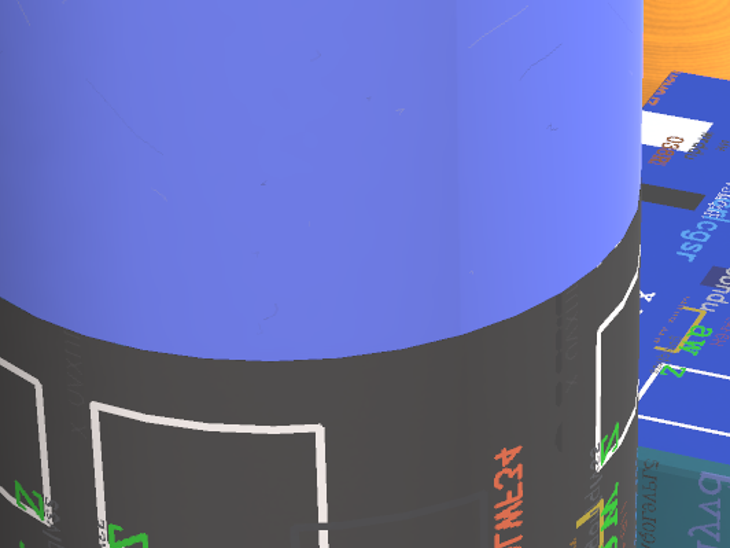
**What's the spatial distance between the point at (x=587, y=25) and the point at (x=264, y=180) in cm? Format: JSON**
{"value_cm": 4.3}

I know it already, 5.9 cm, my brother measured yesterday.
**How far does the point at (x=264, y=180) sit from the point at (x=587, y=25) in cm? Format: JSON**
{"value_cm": 5.9}

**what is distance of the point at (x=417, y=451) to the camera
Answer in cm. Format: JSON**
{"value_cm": 60.5}

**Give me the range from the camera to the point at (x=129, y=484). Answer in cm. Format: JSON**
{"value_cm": 61.1}

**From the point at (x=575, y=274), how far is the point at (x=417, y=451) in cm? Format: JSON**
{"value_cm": 3.9}

